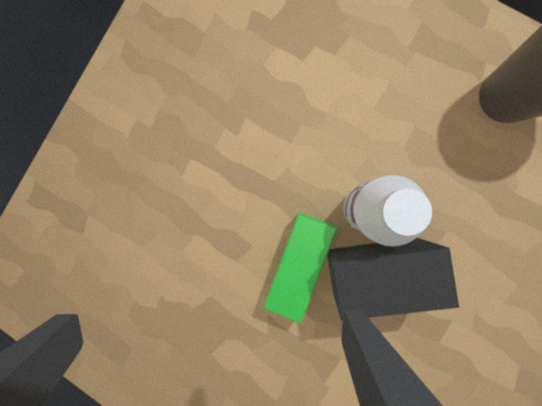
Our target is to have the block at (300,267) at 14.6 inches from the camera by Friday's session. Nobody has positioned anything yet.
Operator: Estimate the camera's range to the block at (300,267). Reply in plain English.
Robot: Seen from the camera, the block at (300,267) lies at a depth of 11.7 inches.
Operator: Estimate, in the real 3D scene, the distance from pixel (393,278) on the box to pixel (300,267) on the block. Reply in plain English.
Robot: Between pixel (393,278) on the box and pixel (300,267) on the block, the distance is 3.3 inches.
